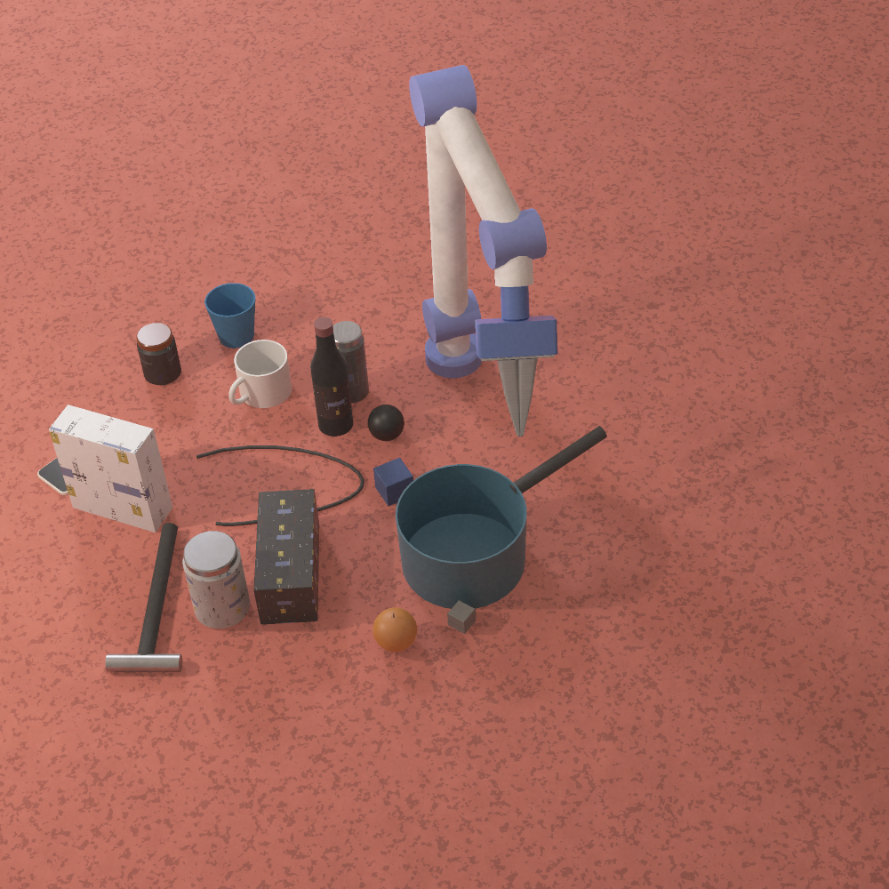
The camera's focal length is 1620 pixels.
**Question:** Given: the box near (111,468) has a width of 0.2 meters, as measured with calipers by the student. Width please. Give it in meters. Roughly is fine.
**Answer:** 0.2 meters

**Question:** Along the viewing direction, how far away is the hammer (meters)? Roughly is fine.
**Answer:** 2.7 meters

